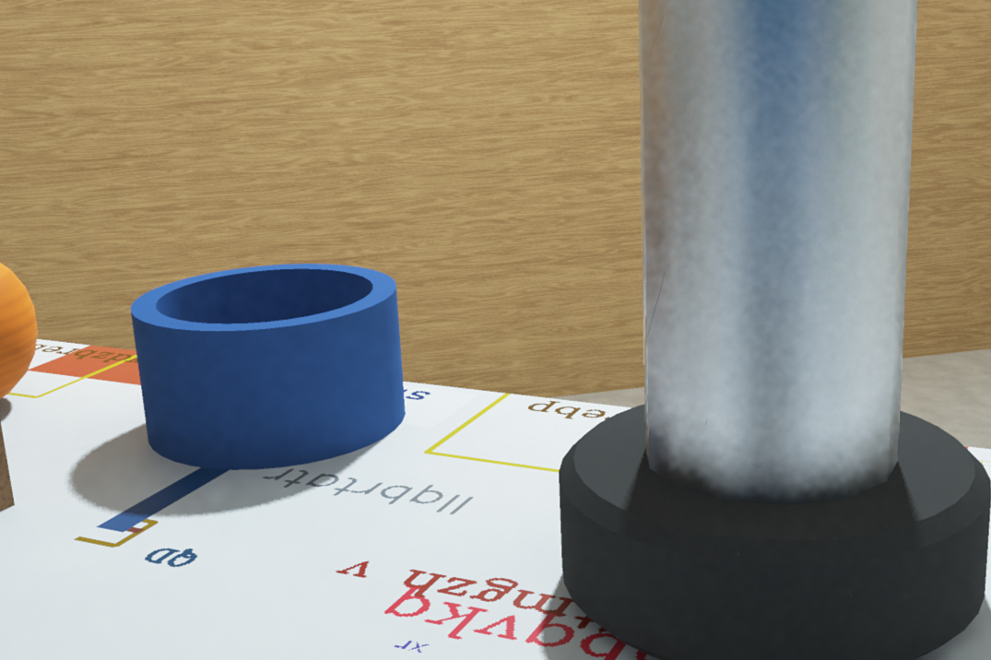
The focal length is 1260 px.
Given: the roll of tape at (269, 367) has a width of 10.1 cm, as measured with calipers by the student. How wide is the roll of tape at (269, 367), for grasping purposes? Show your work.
Real size = 10.1 cm (from the question)
Answer: 10.1 cm
